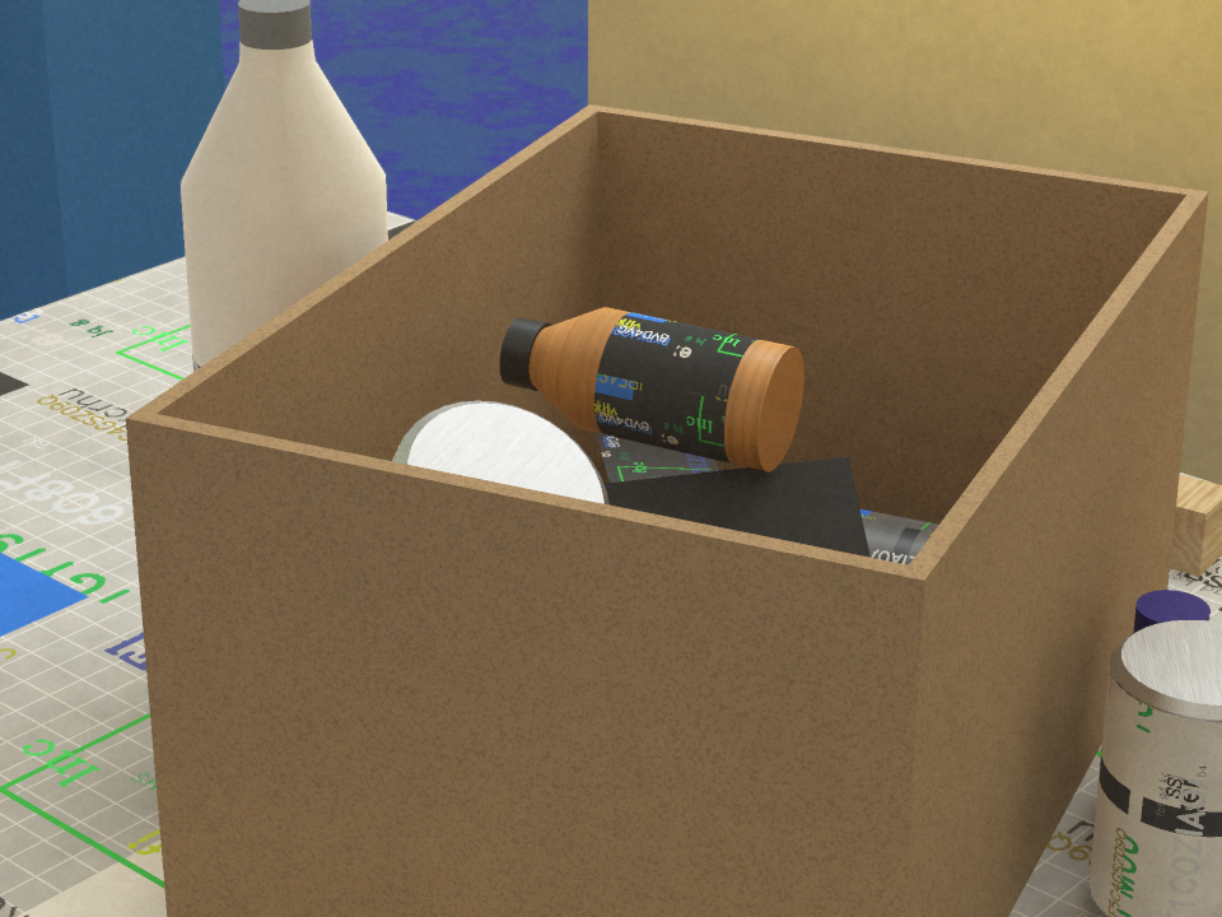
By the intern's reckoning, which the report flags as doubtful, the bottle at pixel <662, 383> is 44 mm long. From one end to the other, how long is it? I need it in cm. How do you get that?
Distance from the camera ≈ 113.1 cm
Opposite edges: (502, 348), (798, 413)
Apparent size = √((798 − 502)² + (413 − 348)²) = 303 px
Focal length ≈ 2670 px
Physical size = distance from the camera × apparent size / focal length = 113.1 × 303 / 2670 = 12.8 cm
